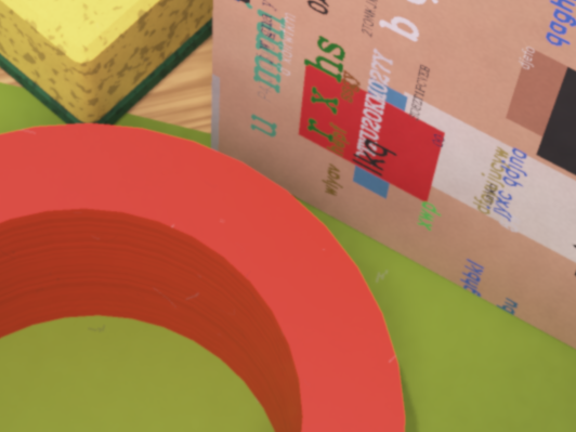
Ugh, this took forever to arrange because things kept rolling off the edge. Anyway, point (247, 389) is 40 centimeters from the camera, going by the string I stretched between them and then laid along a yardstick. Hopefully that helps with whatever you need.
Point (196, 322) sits 39.3 centimeters from the camera.
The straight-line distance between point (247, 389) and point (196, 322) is 2 centimeters.
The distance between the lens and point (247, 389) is 40 centimeters.
